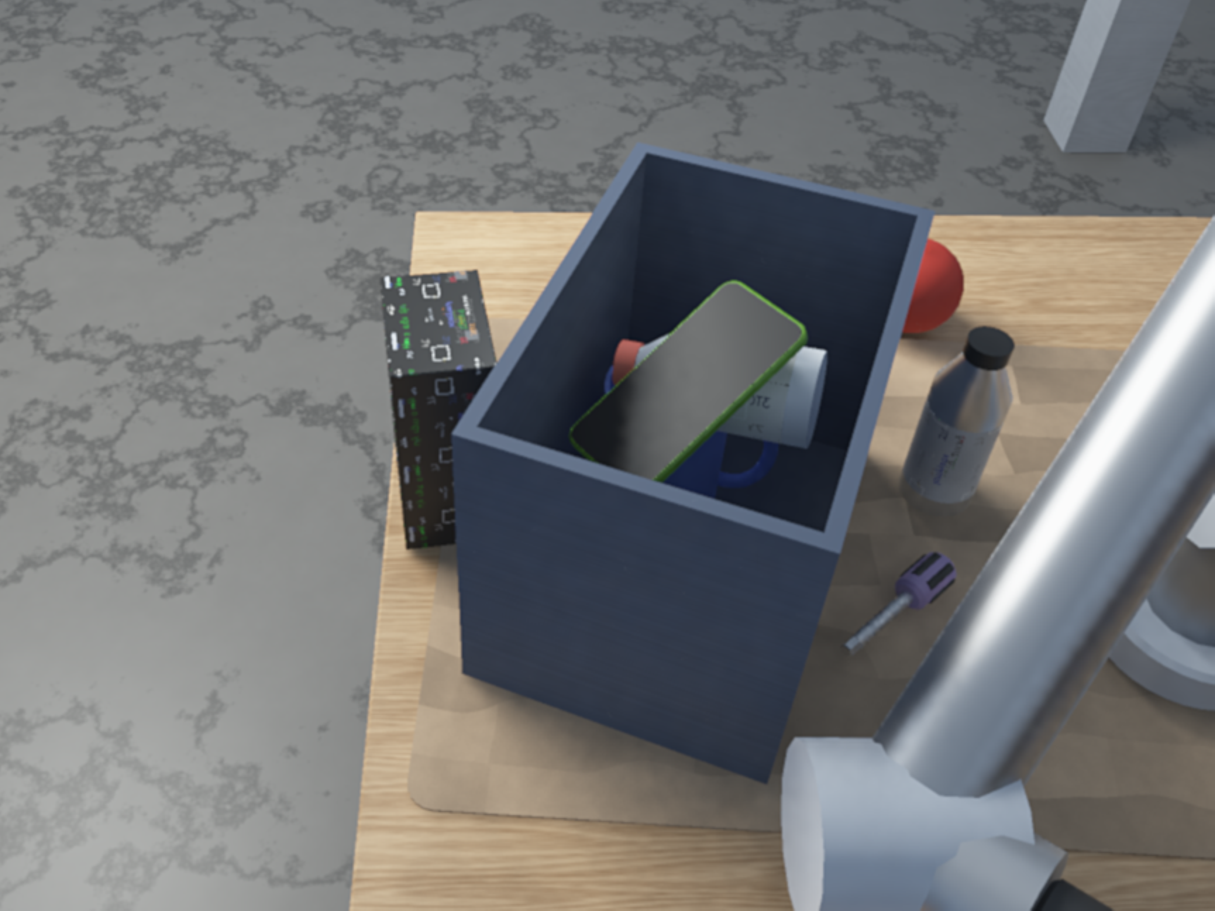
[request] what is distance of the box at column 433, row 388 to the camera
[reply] 0.73m
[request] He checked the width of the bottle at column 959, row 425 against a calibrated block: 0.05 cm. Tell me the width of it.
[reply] Roughly 0.05m. The 0.05 cm figure must have the wrong number or unit.
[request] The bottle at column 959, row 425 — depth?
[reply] 0.8m
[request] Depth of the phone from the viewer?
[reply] 0.71m
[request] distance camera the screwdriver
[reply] 0.79m
